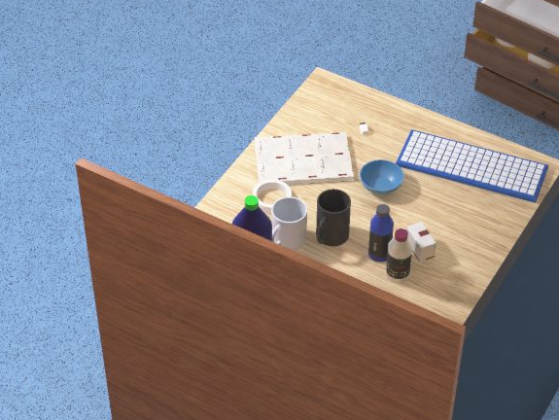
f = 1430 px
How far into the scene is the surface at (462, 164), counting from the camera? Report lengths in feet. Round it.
12
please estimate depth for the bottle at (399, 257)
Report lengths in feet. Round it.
11
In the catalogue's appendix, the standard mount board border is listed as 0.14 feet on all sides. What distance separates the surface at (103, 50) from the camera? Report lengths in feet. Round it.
16
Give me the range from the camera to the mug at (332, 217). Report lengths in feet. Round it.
11
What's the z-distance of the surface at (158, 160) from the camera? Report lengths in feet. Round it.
15
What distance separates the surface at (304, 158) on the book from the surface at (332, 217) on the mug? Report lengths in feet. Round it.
1
